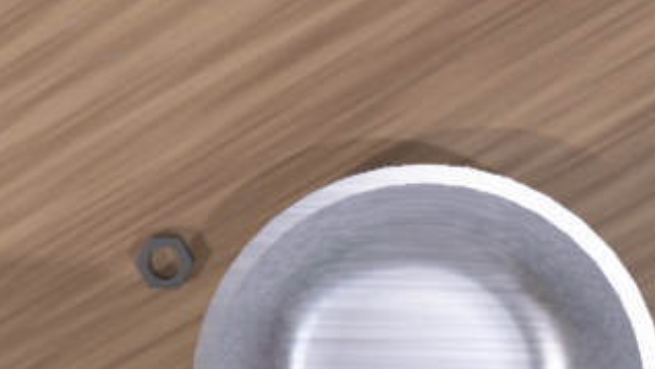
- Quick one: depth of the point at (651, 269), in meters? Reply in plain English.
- The point at (651, 269) sits about 0.21 m away.
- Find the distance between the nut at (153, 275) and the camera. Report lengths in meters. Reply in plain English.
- I'd estimate 0.2 m.
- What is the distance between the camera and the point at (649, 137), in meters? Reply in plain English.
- 0.21 m.
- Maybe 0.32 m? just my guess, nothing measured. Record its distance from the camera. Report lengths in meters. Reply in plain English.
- Close to 0.21 m.
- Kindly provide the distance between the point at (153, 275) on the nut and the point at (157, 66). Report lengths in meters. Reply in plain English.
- 0.04 m
